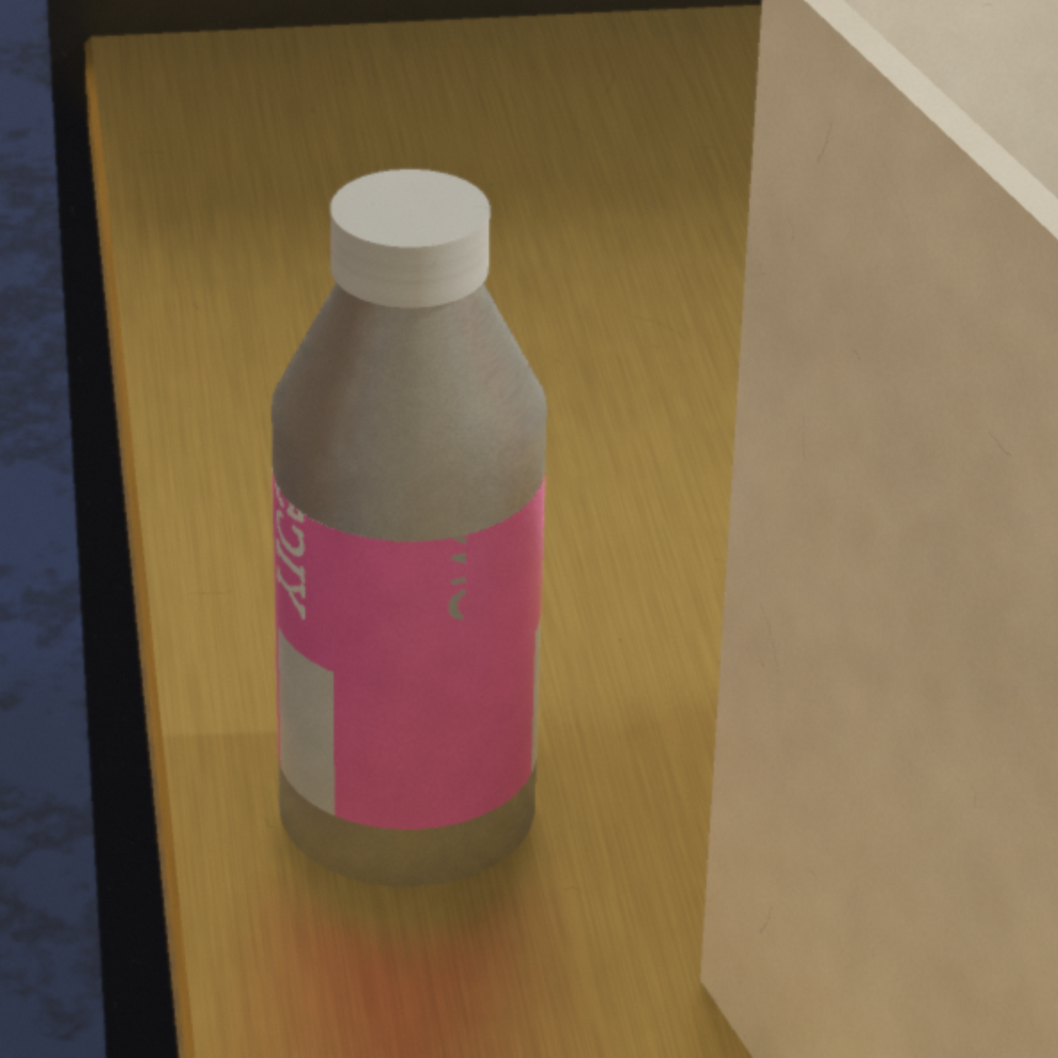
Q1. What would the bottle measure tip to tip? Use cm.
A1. I'd say 14.9 centimeters.

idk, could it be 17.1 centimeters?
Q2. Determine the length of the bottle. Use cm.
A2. It's 14.9 centimeters long.

